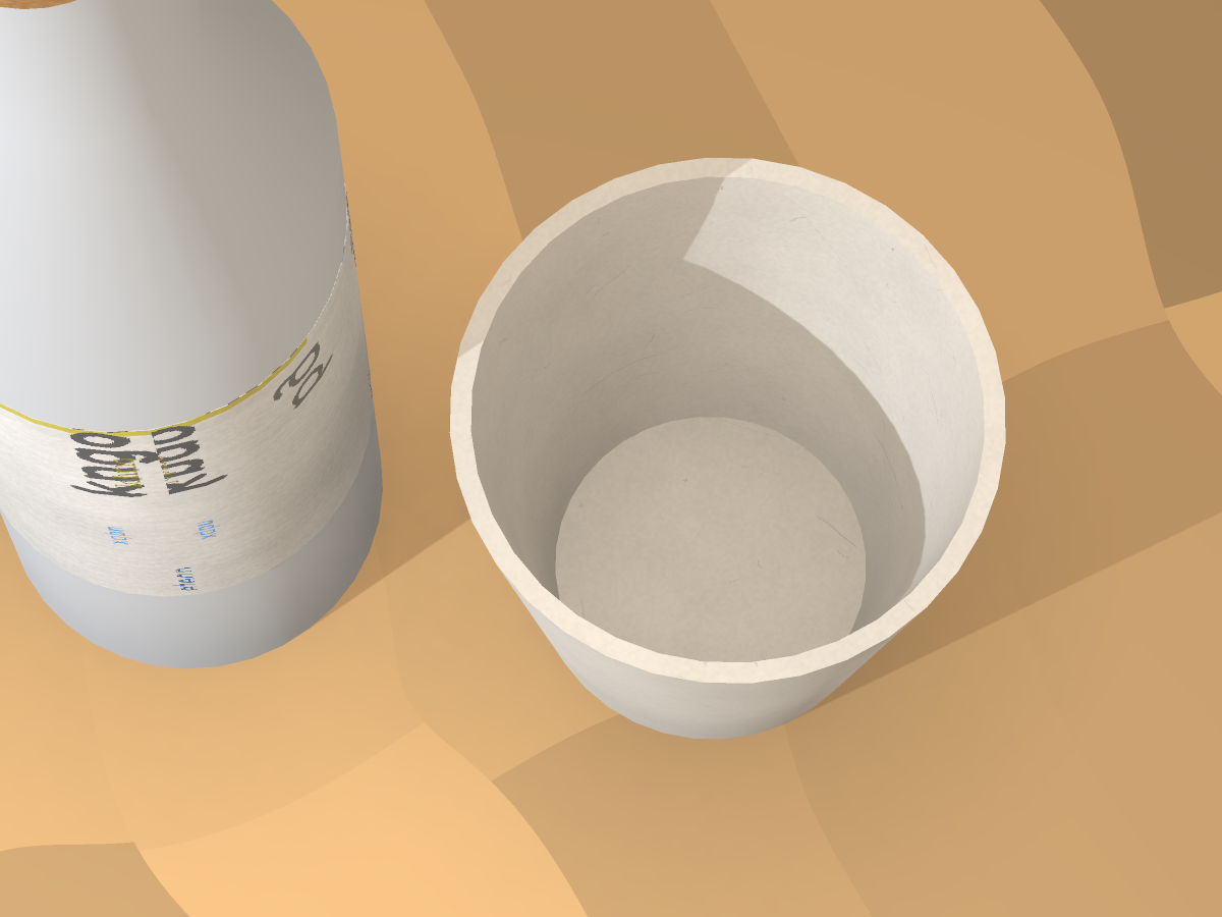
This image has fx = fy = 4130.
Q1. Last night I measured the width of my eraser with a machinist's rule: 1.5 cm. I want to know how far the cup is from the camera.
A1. About 65.9 cm.

